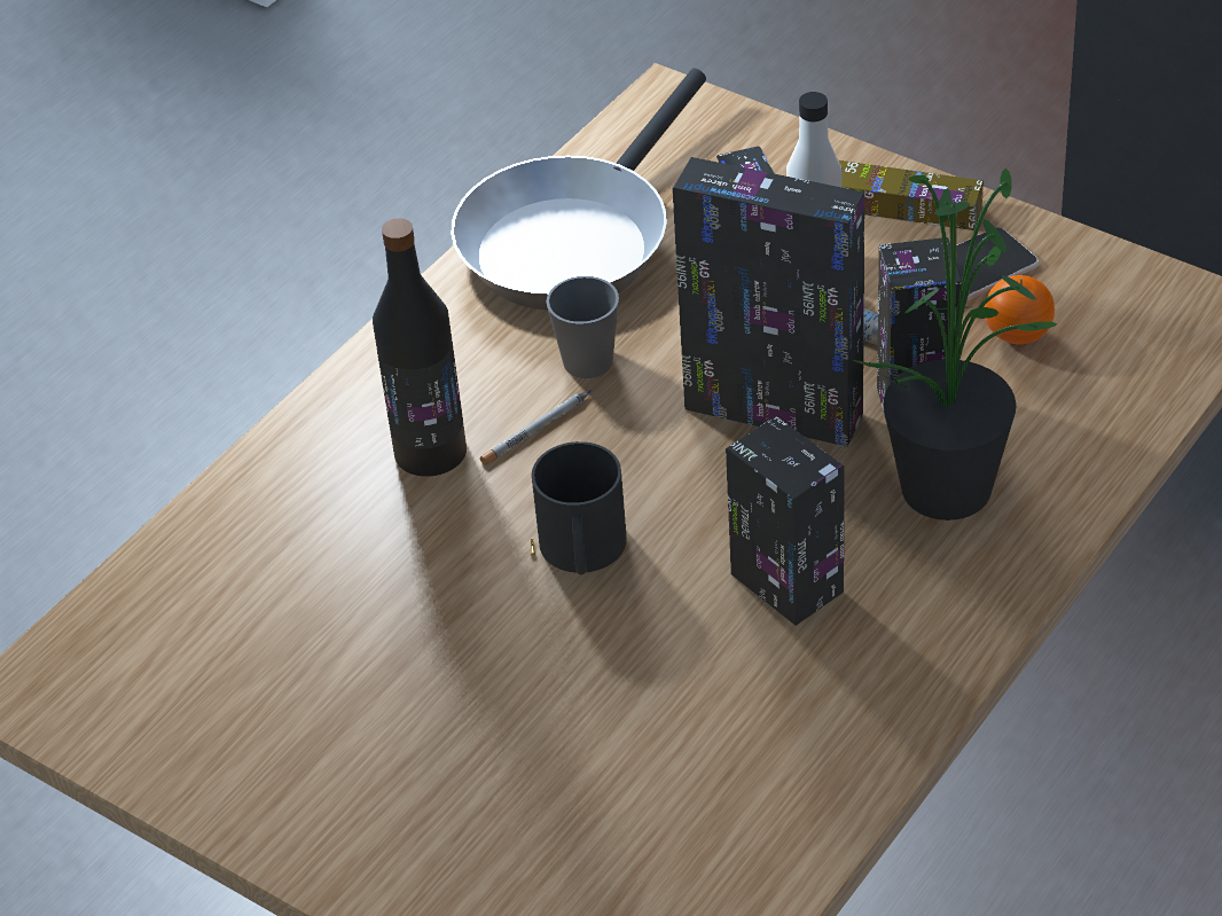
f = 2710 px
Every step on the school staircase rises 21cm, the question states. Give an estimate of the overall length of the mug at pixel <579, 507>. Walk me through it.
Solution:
Distance from the camera: about 268.1 cm
Opposite edges: (572, 443), (587, 571)
Span in the image = sqrt((587 - 572)^2 + (571 - 443)^2) = 129 px
Actual span = distance from the camera * span in the image / focal length = 268.1 * 129 / 2710 = 12.8 cm
